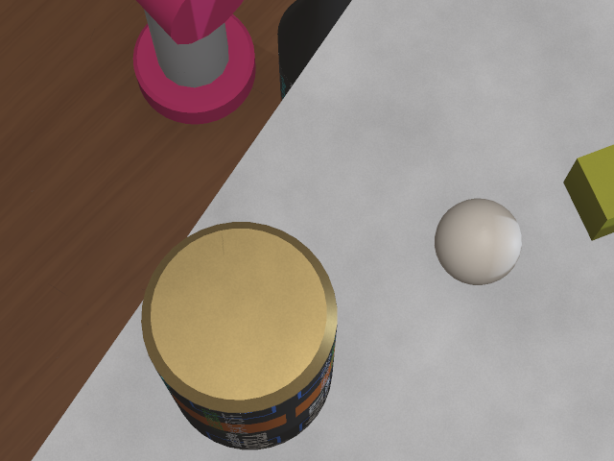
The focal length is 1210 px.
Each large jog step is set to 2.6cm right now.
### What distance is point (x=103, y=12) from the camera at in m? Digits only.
1.183

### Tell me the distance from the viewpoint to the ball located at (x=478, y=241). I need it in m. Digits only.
0.536

